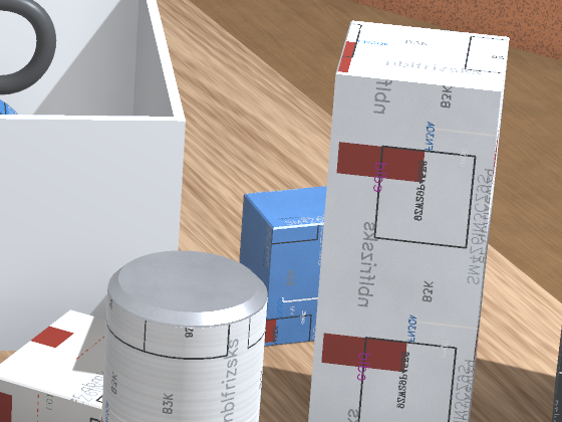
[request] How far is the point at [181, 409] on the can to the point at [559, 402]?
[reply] 0.2 m.
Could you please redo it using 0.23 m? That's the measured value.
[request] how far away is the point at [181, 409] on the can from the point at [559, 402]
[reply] 0.23 m.
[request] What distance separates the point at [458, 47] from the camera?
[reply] 1.53 m.
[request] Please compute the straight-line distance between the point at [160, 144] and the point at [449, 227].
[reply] 0.19 m.
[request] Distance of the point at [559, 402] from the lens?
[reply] 1.55 m.
